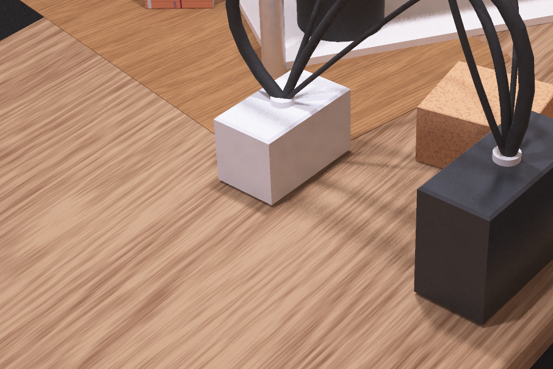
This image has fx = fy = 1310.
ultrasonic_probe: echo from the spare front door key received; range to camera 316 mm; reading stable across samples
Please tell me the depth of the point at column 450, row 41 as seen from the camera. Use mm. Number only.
1166
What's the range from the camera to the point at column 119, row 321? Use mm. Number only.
882
